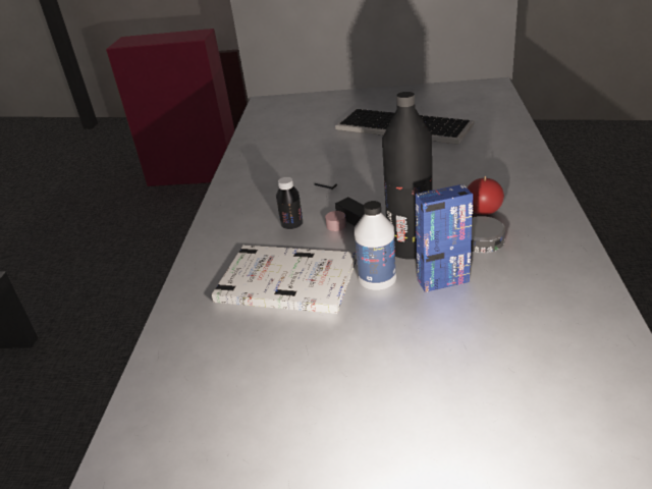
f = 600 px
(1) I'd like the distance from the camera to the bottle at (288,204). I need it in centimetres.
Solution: It's roughly 125.8 centimetres from the lens.
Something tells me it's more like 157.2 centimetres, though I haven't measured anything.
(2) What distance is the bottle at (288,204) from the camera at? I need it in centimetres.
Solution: 125.8 centimetres, roughly.
